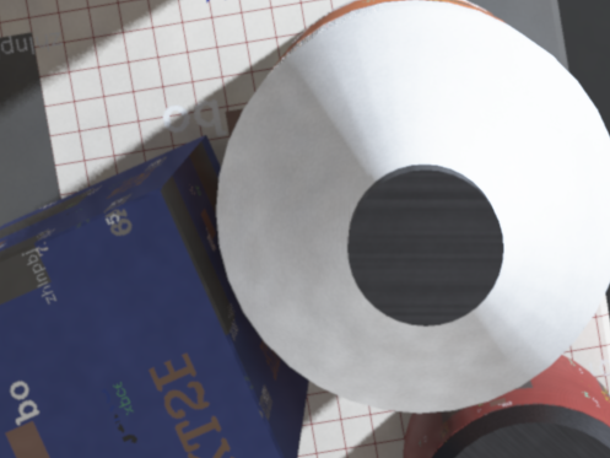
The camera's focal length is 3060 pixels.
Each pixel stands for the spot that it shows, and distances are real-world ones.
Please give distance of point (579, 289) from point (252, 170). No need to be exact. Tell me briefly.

I get 7 cm.

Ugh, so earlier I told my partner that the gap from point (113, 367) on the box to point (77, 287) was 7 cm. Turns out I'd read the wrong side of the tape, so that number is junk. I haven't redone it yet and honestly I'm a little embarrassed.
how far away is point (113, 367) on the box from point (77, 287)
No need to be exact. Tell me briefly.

About 2 cm.

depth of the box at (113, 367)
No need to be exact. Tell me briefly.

Roughly 71 cm.

